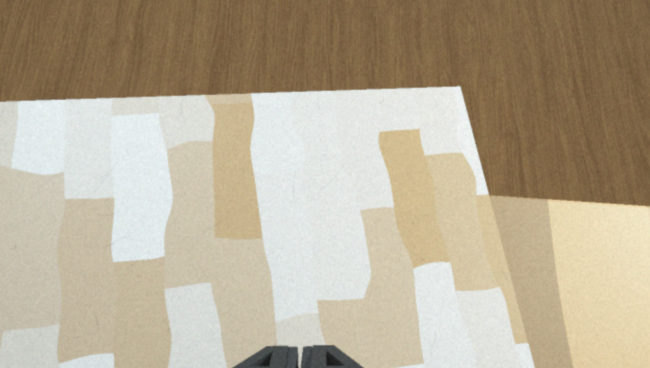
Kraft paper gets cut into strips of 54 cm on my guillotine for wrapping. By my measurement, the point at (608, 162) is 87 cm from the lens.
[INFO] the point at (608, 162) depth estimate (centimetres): 87
